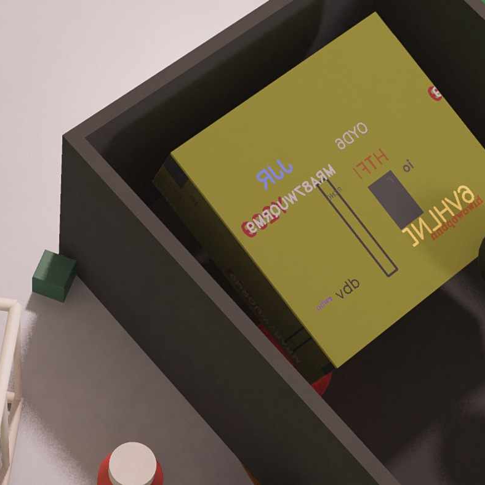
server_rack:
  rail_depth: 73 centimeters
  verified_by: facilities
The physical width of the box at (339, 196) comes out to 19 centimeters.
